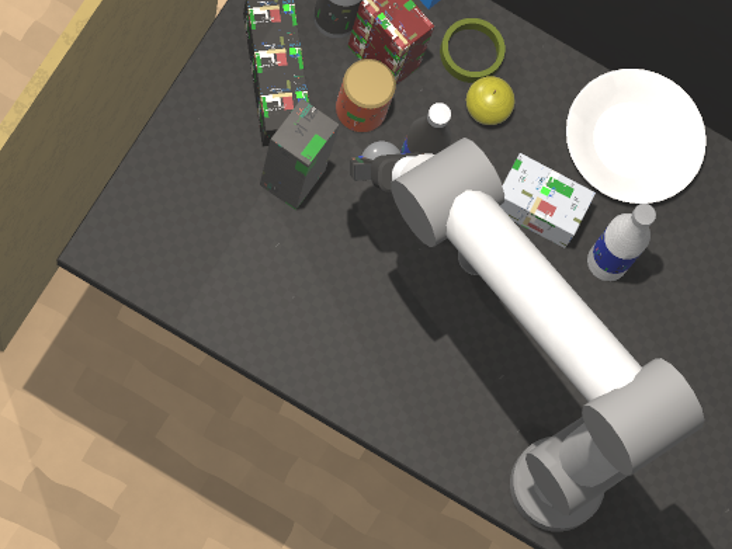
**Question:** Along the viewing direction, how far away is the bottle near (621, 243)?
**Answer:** 3.18 metres

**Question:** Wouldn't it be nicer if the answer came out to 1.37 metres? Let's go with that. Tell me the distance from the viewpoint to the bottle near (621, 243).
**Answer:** 3.18 metres

